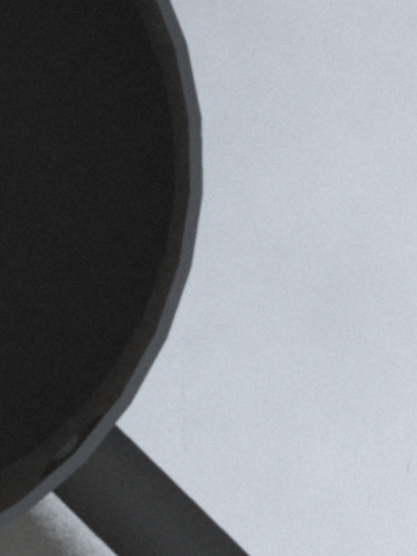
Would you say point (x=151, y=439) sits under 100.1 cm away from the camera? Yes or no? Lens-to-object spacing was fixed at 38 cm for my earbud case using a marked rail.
yes
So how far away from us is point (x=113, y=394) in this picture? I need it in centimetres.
76 cm
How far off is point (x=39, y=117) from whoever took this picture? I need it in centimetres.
84.1 cm
